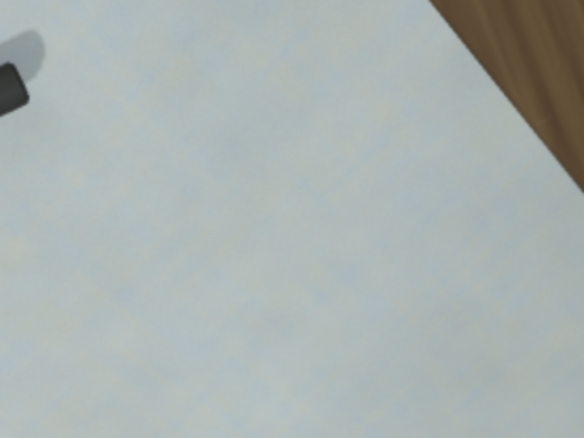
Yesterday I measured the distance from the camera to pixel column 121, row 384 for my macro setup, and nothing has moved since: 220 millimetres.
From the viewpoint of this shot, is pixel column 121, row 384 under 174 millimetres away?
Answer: no
